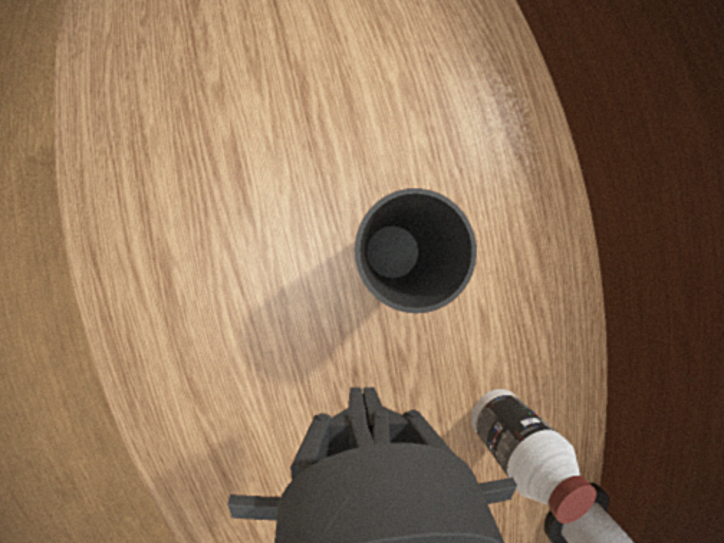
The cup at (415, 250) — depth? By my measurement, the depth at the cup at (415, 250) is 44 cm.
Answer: 44 cm
